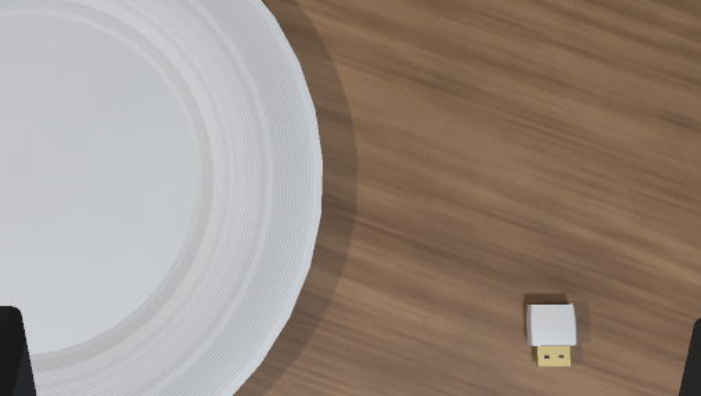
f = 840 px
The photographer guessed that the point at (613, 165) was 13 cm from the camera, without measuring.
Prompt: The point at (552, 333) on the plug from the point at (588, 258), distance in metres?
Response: 0.039 m

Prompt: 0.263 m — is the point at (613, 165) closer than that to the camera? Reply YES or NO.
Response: NO

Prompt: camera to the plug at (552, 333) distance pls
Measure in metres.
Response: 0.362 m

